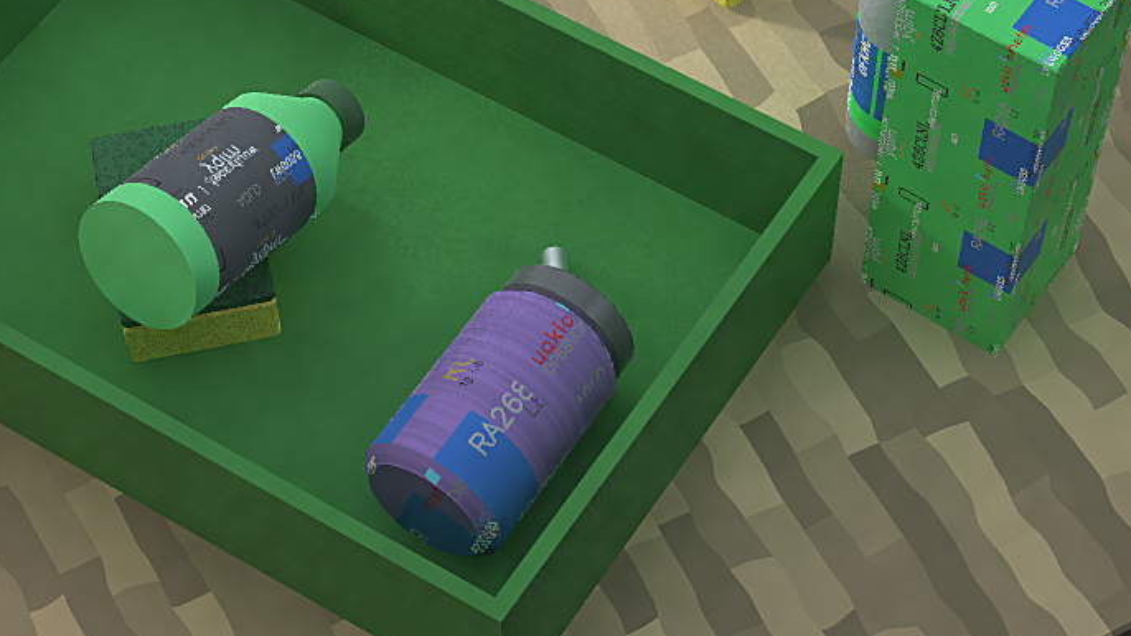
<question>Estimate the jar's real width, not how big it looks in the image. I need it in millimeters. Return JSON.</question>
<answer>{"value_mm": 63}</answer>
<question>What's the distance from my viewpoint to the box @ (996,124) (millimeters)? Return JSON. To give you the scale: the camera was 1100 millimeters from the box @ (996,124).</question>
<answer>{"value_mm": 1100}</answer>
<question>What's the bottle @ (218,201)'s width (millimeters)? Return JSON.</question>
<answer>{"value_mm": 59}</answer>
